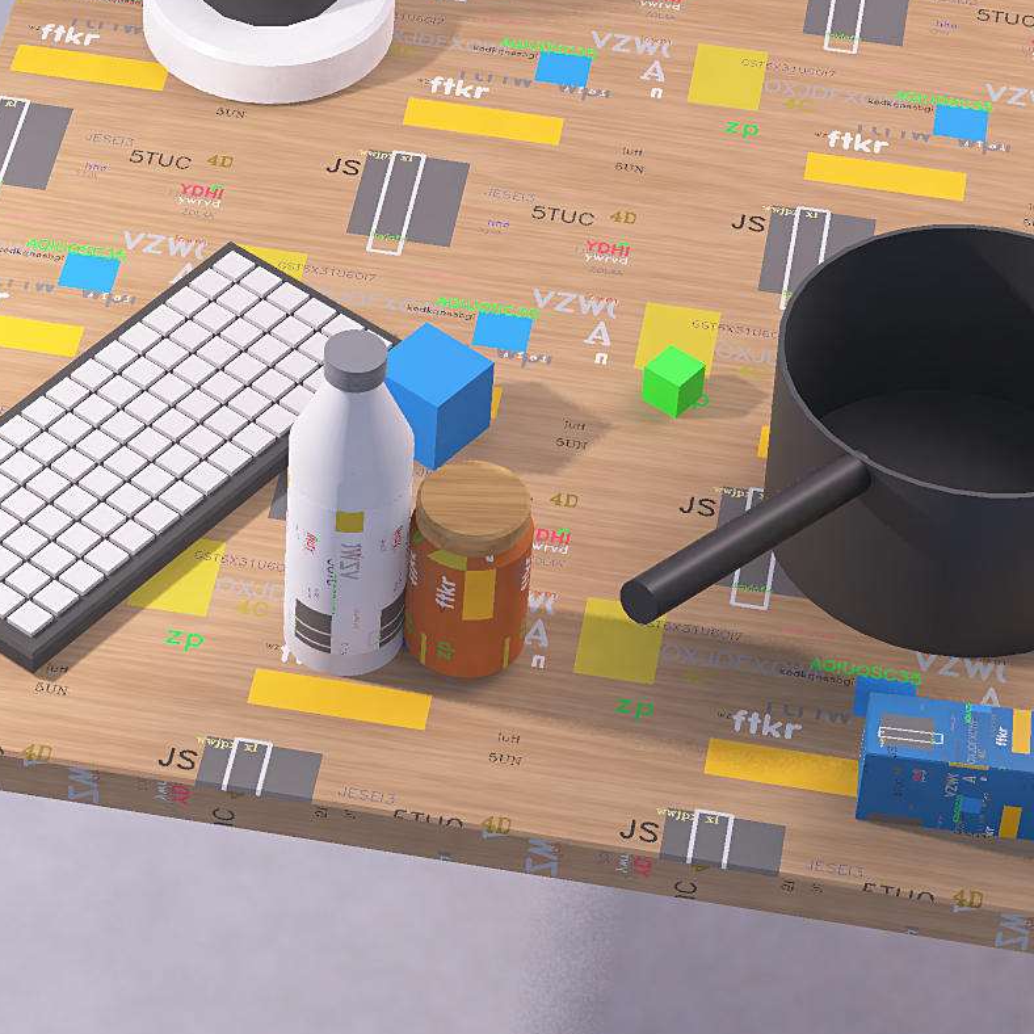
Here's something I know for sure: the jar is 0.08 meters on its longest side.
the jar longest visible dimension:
0.08 meters.
